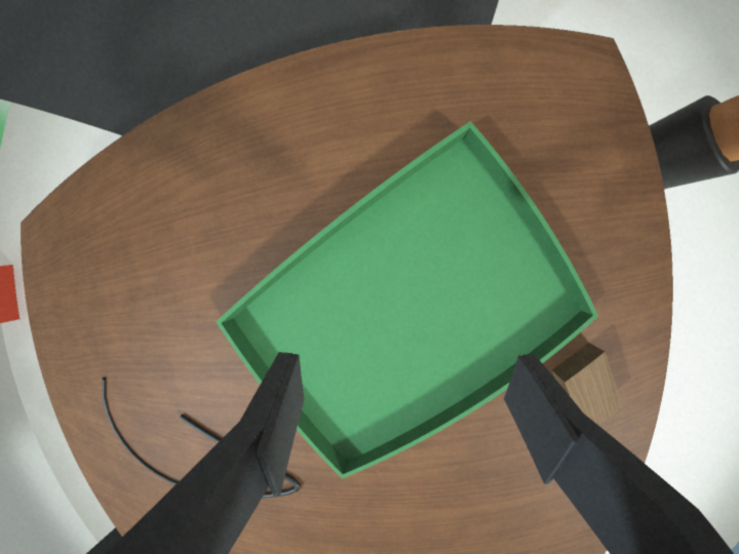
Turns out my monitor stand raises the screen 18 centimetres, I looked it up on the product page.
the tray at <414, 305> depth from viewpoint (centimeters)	21.4
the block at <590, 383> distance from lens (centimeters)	17.7
